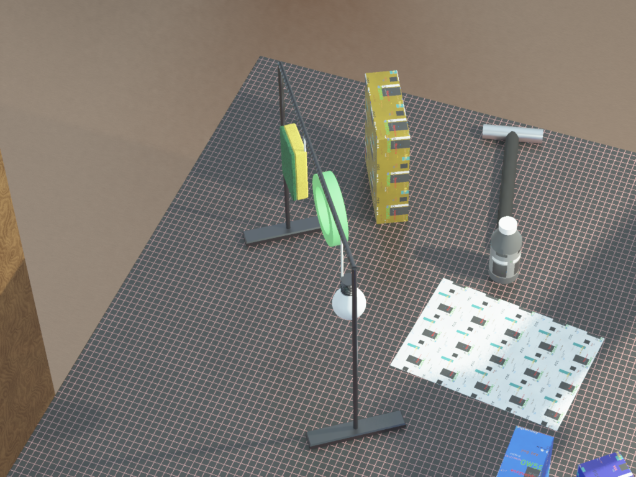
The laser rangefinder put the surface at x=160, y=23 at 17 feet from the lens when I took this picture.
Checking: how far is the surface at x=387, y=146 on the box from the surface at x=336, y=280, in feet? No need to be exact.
About 1 foot.
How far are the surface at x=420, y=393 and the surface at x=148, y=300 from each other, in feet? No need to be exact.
About 2 feet.
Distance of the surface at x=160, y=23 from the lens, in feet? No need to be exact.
17 feet.
